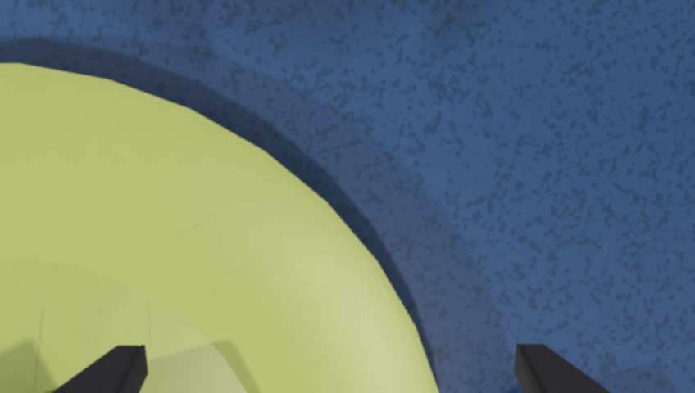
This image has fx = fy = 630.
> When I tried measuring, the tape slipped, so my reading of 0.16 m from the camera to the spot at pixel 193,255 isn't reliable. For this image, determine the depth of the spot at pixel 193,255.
Approximately 0.187 m.
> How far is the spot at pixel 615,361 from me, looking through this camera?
About 0.215 m from the camera.
